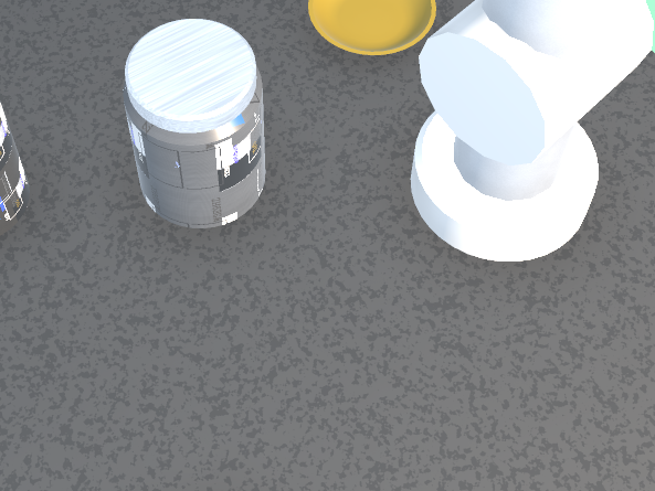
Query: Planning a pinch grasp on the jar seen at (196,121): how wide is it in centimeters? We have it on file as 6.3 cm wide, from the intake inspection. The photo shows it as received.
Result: 6.3 cm
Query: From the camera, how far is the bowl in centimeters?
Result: 67.2 cm
